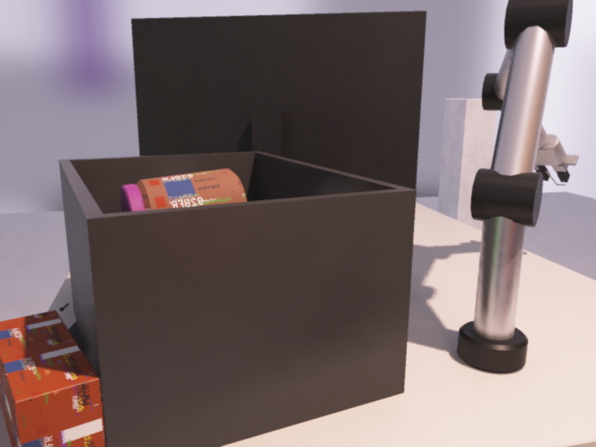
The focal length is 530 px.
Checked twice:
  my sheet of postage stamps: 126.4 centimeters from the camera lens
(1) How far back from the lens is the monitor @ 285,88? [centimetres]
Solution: Around 95.3 cm
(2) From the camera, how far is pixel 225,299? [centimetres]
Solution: Around 44.7 cm
